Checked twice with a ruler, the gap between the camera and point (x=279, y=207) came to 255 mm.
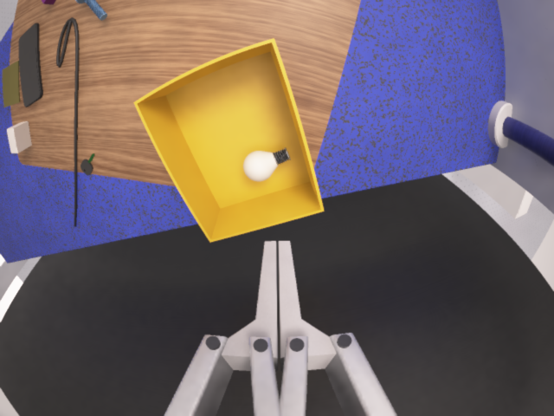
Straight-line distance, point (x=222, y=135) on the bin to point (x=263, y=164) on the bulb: 63 mm.
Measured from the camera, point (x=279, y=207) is 255 mm away.
